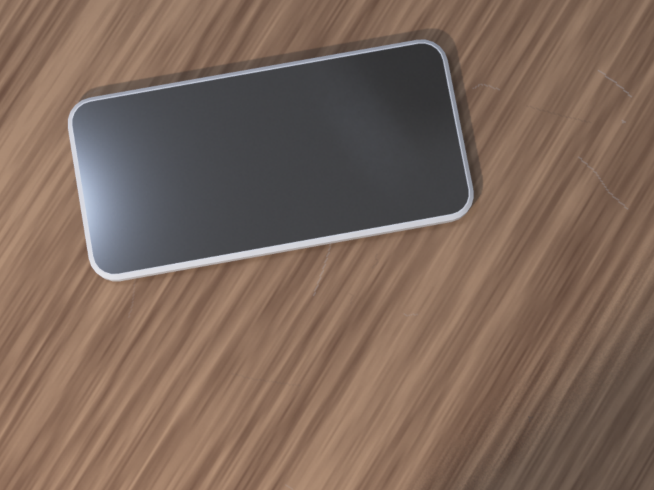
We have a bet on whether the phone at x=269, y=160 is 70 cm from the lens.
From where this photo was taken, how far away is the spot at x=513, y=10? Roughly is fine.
The distance from the camera to the spot at x=513, y=10 is 60 cm.
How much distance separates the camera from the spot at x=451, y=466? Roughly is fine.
The spot at x=451, y=466 has a depth from the camera of 57 cm.
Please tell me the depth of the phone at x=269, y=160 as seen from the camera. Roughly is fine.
Seen from the camera, the phone at x=269, y=160 lies at a depth of 58 cm.
